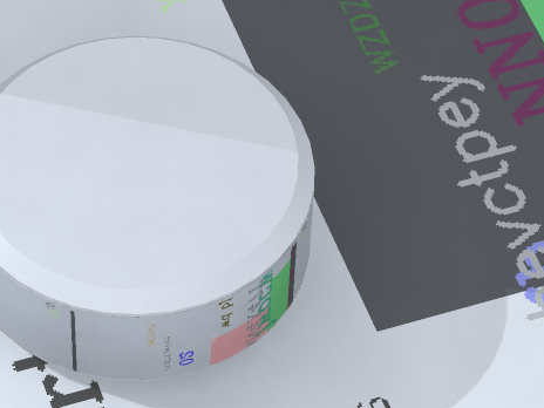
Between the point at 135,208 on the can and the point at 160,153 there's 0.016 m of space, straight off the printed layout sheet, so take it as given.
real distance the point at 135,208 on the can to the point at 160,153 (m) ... 0.016
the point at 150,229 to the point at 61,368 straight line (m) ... 0.04
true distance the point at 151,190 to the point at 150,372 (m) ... 0.039
